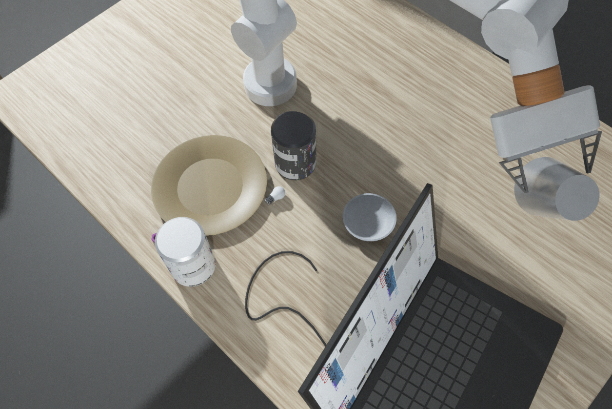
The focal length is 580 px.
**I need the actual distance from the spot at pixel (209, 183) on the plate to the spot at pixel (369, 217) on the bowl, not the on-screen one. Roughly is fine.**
Straight line: 29 centimeters.

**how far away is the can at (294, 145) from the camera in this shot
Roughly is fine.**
Around 93 centimeters.

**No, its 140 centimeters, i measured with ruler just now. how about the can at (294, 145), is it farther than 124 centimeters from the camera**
Yes

